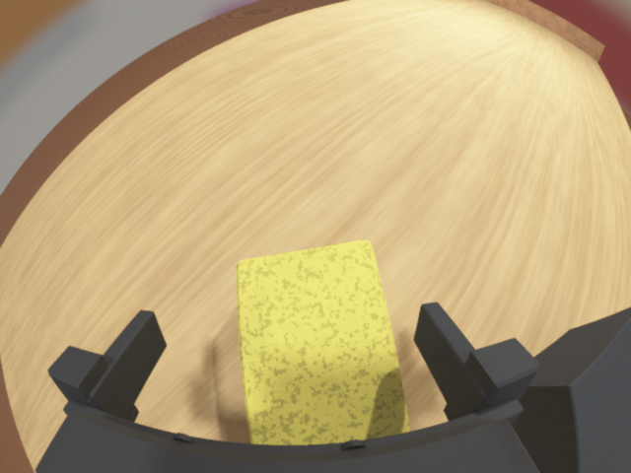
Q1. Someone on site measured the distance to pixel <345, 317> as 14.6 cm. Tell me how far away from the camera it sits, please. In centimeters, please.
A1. 14.6 cm

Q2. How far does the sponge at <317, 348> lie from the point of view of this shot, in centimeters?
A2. roughly 13.9 cm

